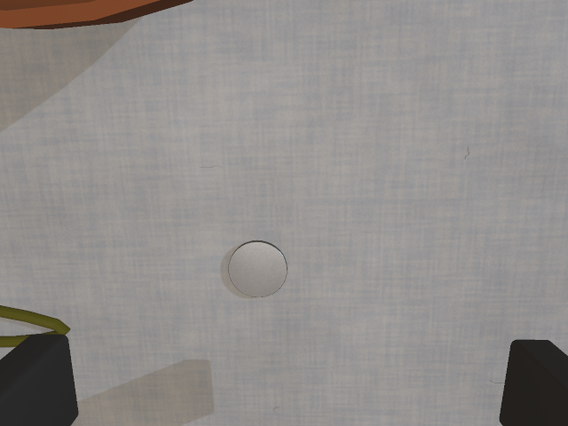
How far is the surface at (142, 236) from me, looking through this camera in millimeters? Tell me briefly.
Looks like 143 millimeters.

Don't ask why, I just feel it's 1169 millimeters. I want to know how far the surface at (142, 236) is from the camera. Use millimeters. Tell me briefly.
About 143 millimeters.

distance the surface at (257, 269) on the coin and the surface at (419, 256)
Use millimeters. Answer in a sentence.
The distance is about 59 millimeters.

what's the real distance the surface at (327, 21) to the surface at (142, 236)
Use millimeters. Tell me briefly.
~99 millimeters

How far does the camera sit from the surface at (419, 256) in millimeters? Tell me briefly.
Somewhere near 141 millimeters.

